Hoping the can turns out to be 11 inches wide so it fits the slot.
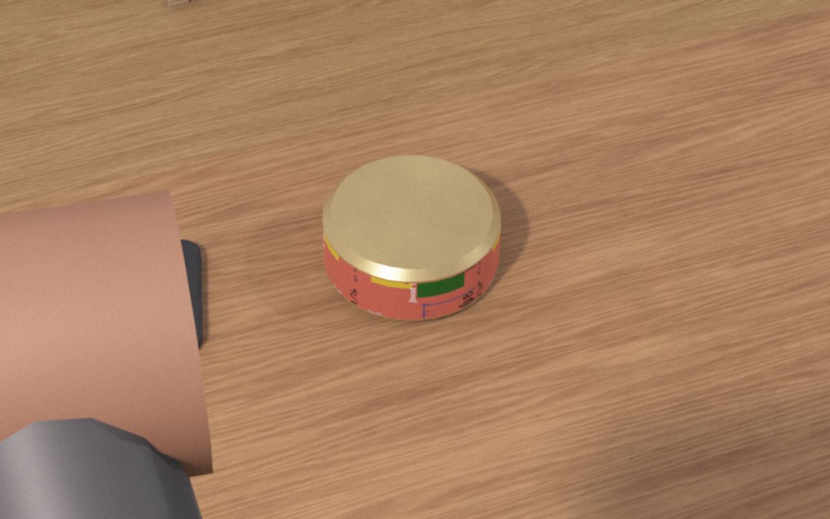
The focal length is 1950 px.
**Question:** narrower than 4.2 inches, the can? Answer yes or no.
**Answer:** yes

